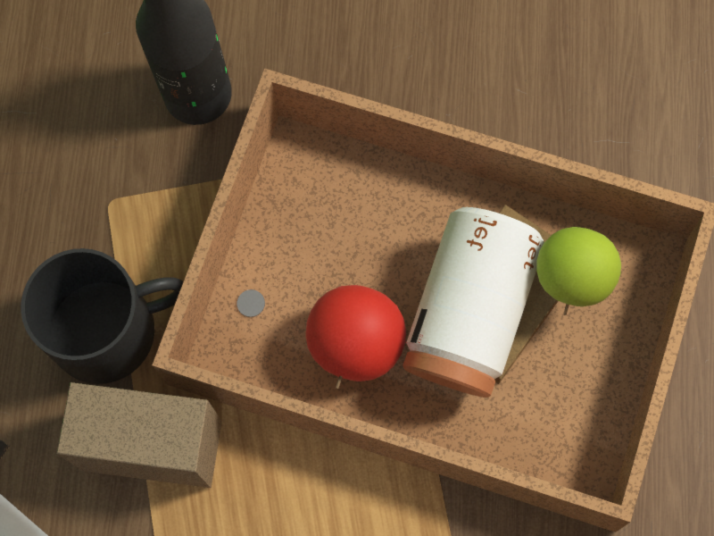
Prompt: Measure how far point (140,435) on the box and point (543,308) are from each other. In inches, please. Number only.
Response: 13.3

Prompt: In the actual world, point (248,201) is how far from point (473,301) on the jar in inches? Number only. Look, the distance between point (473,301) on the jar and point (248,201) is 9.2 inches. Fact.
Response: 9.2

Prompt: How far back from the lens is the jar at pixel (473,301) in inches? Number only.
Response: 43.1

